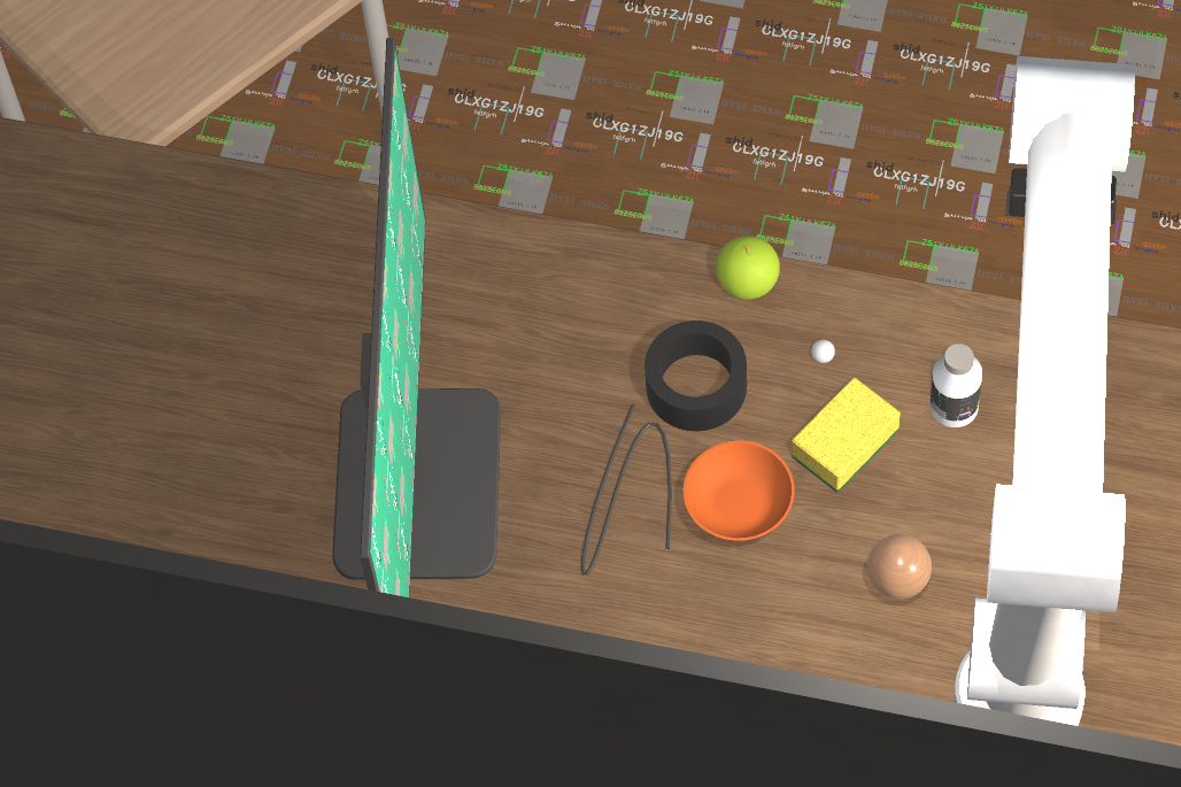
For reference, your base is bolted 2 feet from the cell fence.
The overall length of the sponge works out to 0.4 feet.
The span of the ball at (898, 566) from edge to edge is 0.2 feet.
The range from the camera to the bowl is 11.8 feet.
